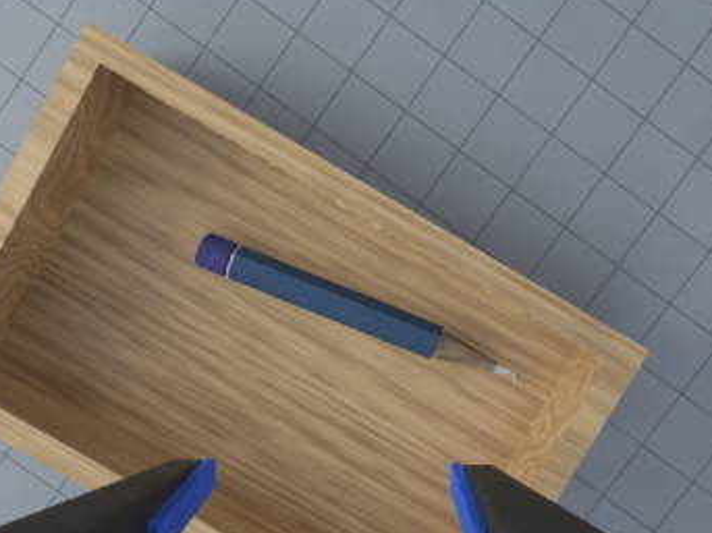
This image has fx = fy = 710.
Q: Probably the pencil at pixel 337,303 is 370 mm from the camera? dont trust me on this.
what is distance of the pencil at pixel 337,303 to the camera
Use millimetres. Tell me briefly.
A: The camera sees the pencil at pixel 337,303 at a depth of 208 mm.
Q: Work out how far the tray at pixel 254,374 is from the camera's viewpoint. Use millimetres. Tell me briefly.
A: Seen from the camera, the tray at pixel 254,374 lies at a depth of 220 mm.
